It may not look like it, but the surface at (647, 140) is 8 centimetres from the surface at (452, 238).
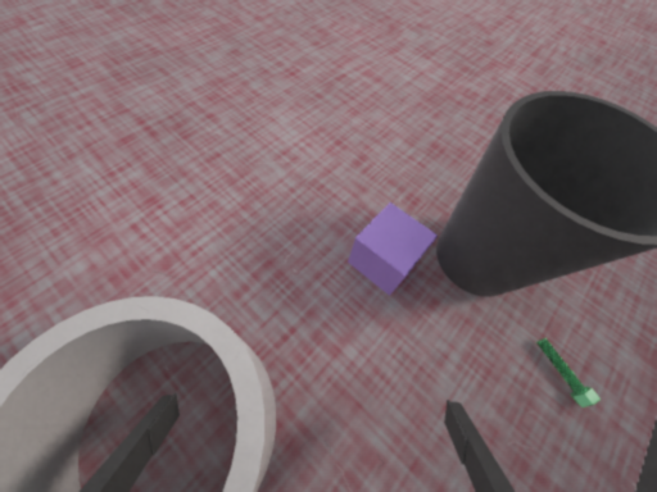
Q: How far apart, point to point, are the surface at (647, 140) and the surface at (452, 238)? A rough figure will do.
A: 8 centimetres
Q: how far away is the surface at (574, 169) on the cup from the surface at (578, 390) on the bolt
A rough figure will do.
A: about 10 centimetres
